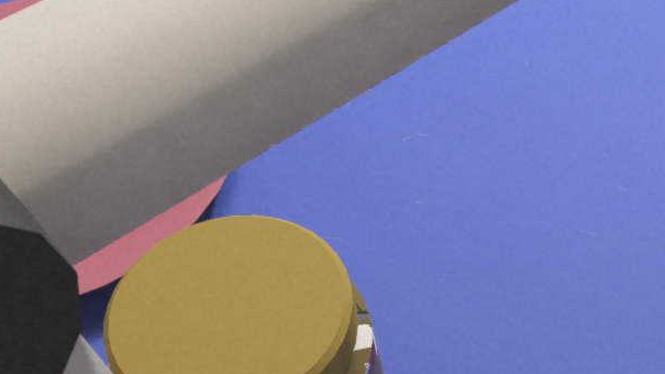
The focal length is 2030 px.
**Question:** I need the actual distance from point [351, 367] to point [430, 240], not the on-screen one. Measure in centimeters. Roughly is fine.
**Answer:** 17

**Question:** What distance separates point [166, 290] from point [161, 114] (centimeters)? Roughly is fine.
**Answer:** 28

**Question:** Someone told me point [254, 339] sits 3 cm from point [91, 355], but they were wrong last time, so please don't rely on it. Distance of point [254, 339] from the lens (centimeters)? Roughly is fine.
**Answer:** 59

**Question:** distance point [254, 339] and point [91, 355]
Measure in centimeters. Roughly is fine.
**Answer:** 23

